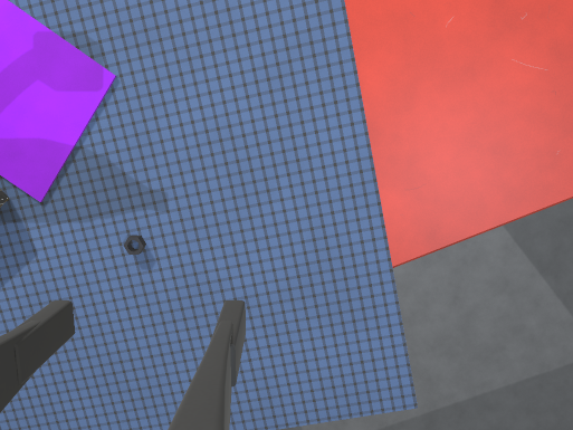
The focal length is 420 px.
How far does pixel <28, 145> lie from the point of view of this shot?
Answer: 29.7 cm
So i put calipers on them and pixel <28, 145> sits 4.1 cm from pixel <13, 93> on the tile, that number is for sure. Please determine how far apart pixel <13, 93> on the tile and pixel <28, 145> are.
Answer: 4.1 cm
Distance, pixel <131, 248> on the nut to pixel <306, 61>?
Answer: 20 cm
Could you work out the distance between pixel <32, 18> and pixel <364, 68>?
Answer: 25.1 cm
